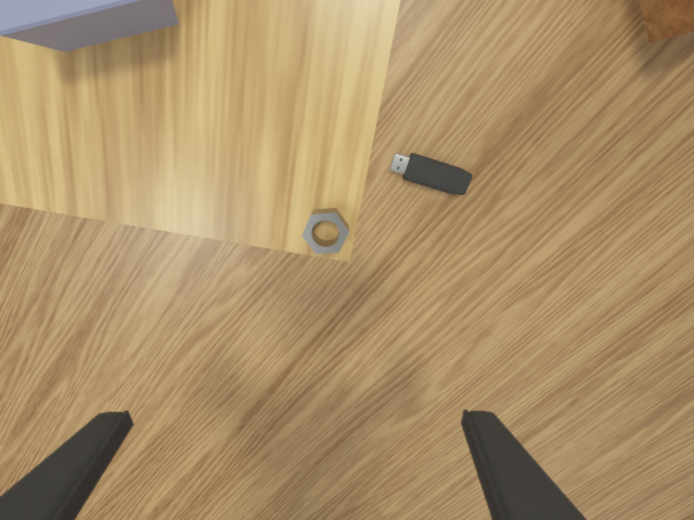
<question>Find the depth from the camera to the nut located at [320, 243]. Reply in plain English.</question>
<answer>Its depth is about 0.17 m.</answer>
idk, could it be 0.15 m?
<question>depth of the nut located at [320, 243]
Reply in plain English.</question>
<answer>0.17 m or so.</answer>
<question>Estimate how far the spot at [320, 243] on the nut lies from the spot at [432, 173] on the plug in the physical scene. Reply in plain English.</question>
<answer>I get 0.06 m.</answer>
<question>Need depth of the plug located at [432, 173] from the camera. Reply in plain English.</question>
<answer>The camera is 0.16 m from the plug located at [432, 173].</answer>
